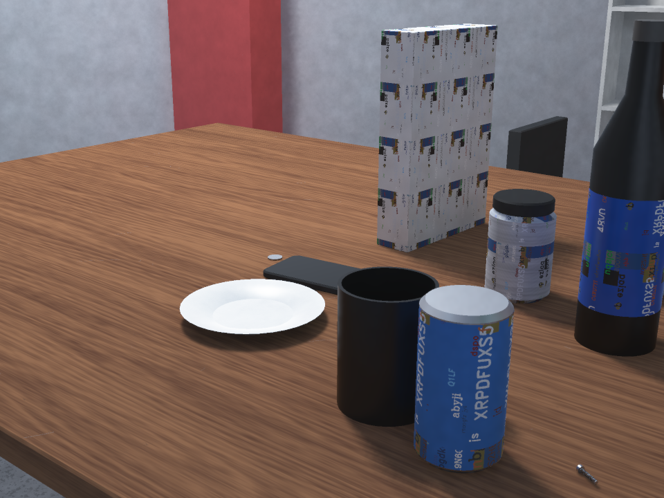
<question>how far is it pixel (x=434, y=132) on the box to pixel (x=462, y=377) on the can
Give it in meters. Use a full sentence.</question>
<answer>Measured point to point, pixel (x=434, y=132) on the box and pixel (x=462, y=377) on the can are 0.537 m apart.</answer>
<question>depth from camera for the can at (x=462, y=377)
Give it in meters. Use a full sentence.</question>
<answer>Seen from the camera, the can at (x=462, y=377) lies at a depth of 0.574 m.</answer>
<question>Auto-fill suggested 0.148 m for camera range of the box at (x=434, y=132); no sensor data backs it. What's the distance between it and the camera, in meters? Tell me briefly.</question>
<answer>The depth of the box at (x=434, y=132) is 1.056 m.</answer>
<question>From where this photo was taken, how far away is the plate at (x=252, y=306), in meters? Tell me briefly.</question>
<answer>The depth of the plate at (x=252, y=306) is 0.887 m.</answer>
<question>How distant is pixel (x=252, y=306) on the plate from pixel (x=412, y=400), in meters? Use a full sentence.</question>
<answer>In the real scene, pixel (x=252, y=306) on the plate and pixel (x=412, y=400) are separated by 0.276 m, point to point.</answer>
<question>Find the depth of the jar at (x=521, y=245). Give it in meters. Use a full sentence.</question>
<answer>The camera is separated from the jar at (x=521, y=245) by 0.882 m.</answer>
